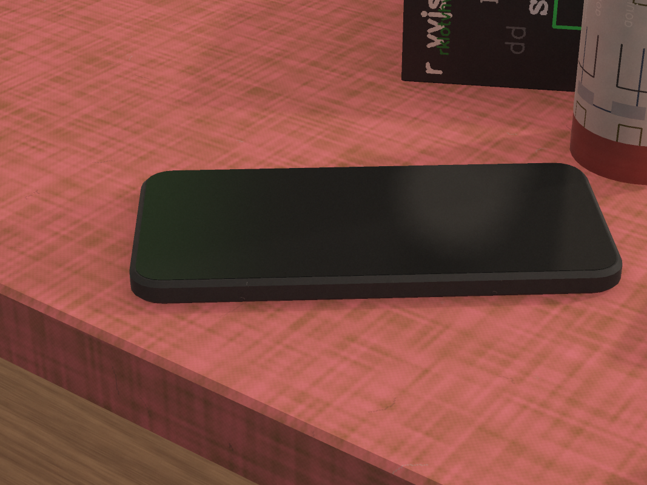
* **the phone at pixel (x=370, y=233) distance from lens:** 44.6 centimeters
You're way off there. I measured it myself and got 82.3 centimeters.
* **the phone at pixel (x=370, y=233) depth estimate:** 82.3 centimeters
